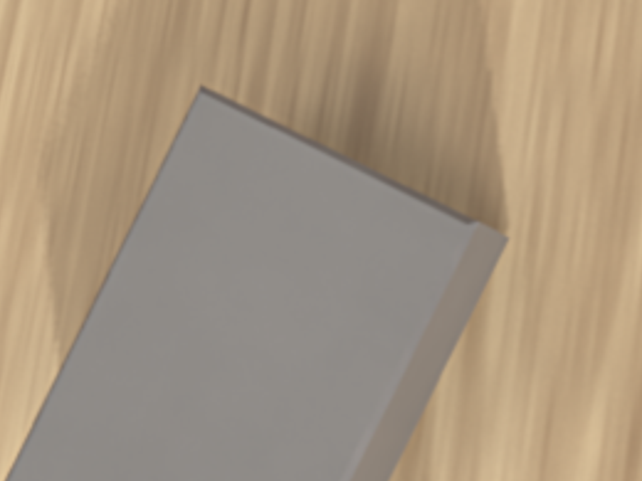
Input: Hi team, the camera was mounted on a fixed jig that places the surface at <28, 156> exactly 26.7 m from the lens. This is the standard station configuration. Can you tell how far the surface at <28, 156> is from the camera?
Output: Roughly 26.7 centimetres. The 26.7 m figure must have the wrong number or unit.
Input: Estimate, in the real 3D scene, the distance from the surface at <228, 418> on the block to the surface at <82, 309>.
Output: 7.9 centimetres.
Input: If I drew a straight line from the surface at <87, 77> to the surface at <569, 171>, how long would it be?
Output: 12.7 centimetres.
